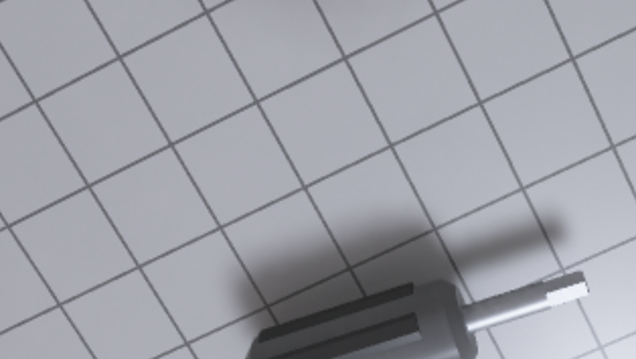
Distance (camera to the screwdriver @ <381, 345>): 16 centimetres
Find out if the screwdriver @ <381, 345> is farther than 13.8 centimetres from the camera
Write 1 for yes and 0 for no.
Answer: 1
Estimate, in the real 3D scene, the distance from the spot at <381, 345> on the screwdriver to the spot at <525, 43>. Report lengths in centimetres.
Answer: 6.5 centimetres
